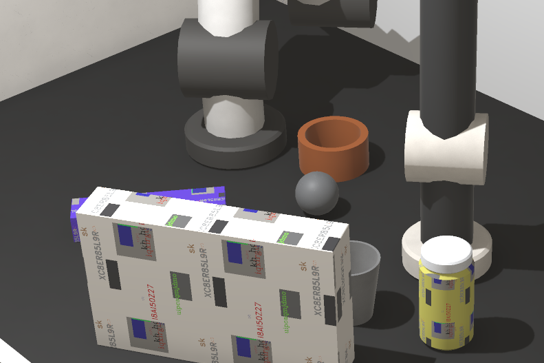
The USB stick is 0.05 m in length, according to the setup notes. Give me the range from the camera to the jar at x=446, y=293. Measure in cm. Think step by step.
True size ≈ 13.2 cm
Edges: (446, 235), (446, 350)
Size in pixels = 350 - 235 = 115 px
Focal length ≈ 1510 px
Distance from the camera = focal length · true size / size in pixels = 1510 · 13.2 / 115 = 173.3 cm
